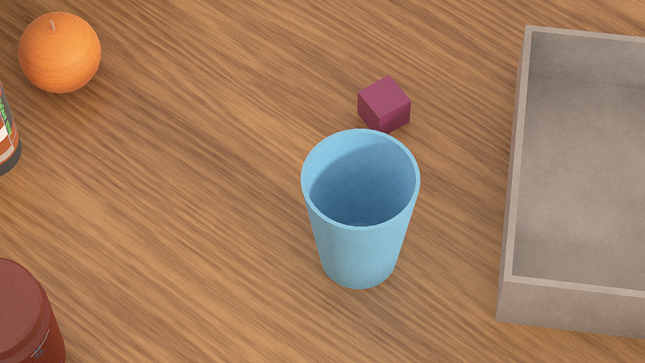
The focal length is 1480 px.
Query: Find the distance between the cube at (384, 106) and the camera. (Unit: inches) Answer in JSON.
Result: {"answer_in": 46.1}
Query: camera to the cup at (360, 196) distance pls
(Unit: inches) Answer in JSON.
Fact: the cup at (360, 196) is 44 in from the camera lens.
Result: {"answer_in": 44}
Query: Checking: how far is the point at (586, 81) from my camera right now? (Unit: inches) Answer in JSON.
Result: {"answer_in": 47.7}
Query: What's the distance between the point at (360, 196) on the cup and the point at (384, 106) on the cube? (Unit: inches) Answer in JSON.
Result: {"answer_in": 3.5}
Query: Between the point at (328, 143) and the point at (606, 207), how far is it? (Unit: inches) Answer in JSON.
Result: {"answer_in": 9.5}
